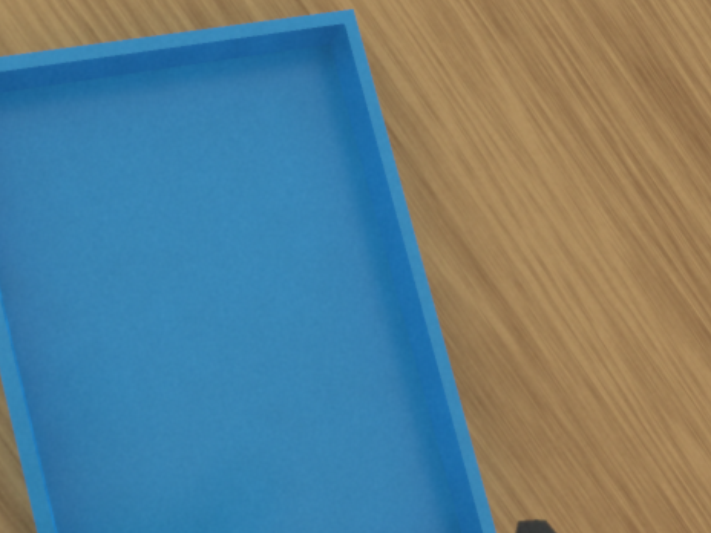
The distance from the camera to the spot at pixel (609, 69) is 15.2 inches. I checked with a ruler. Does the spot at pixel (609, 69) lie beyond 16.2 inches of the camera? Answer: no
